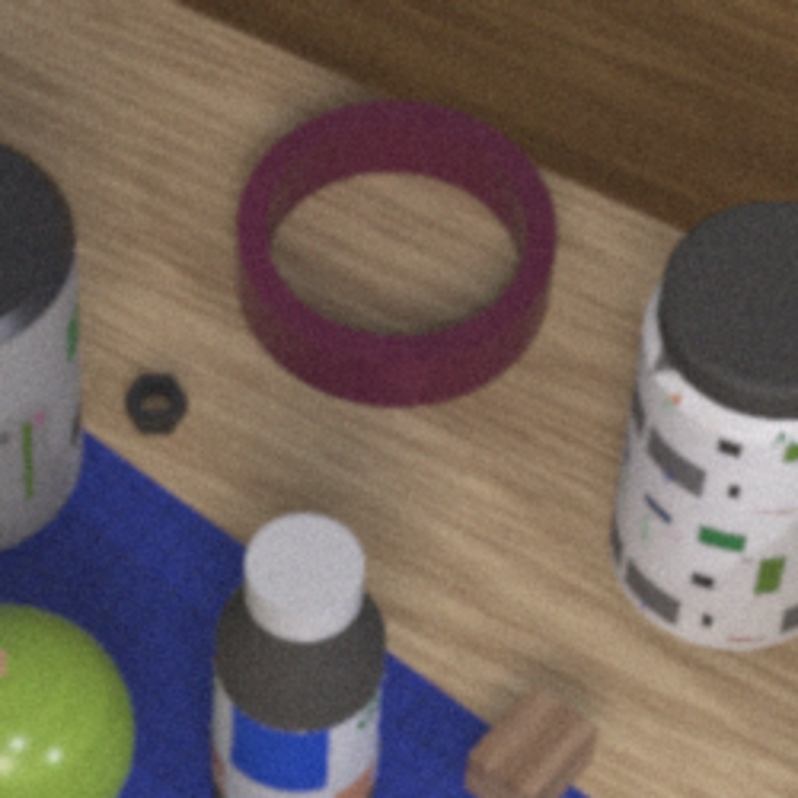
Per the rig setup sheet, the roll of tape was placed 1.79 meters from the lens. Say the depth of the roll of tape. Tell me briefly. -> It's 1.79 meters away.
